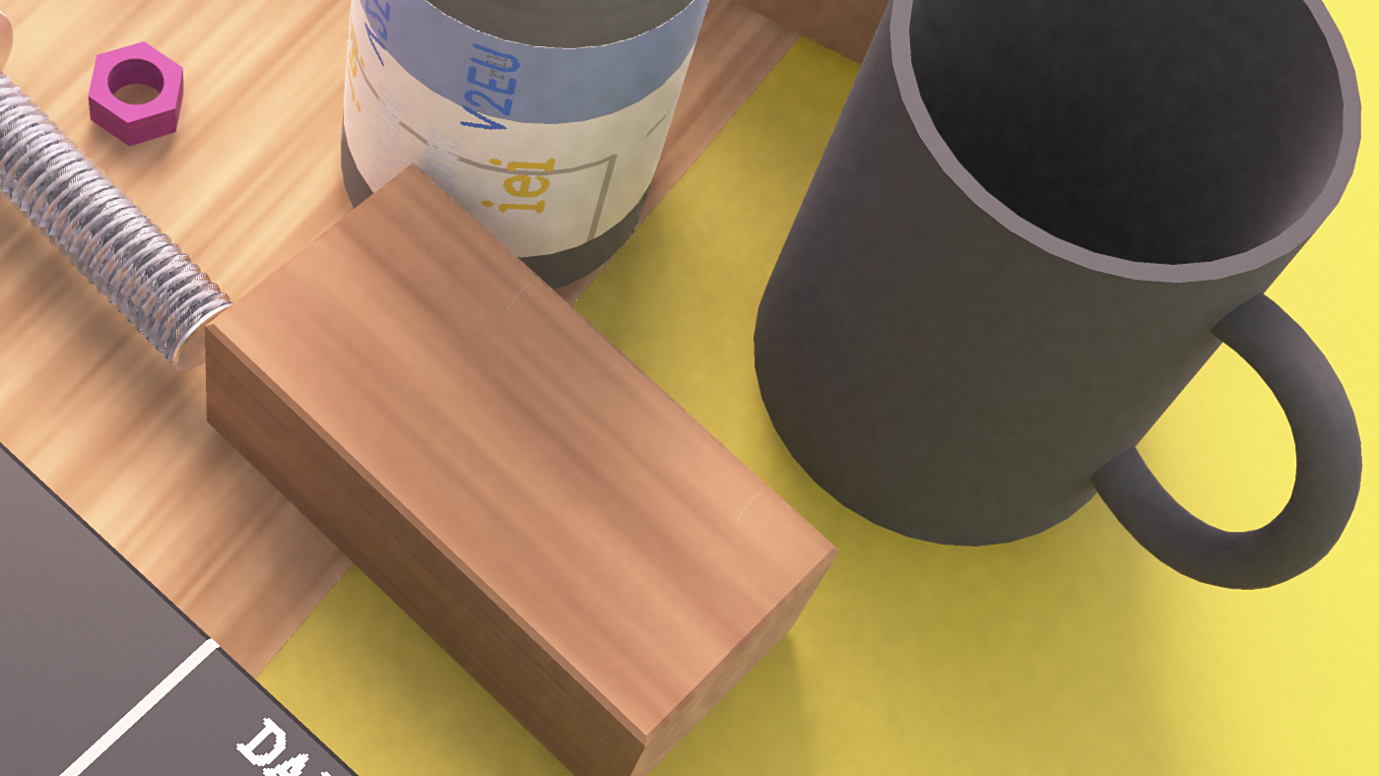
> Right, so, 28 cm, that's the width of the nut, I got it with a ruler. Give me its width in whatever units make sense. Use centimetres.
Roughly 1.7 cm. The 28 cm figure must have the wrong number or unit.
